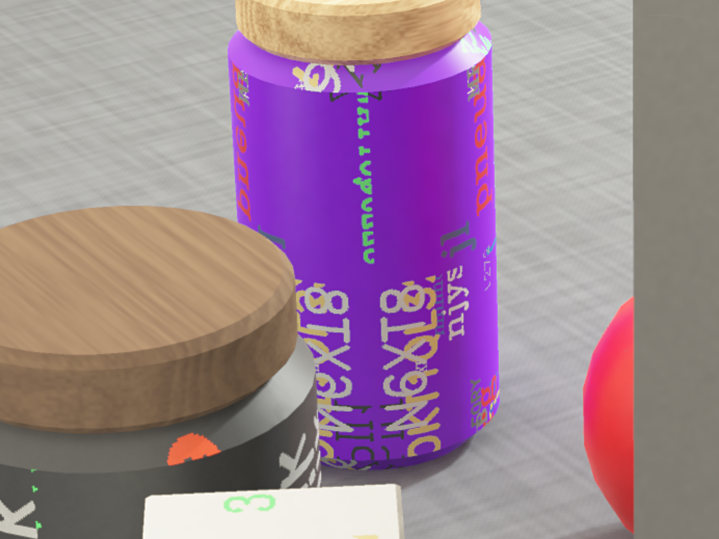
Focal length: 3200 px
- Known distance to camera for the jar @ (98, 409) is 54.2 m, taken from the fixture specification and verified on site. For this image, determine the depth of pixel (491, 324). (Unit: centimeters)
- 79.1 centimetres
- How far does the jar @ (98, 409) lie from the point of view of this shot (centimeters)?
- I think there's been a mix-up: it looks like 54.2 centimetres, not 54.2 m.
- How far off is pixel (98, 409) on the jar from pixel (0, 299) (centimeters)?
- 3.2 centimetres
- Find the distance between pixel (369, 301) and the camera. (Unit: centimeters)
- 76.5 centimetres
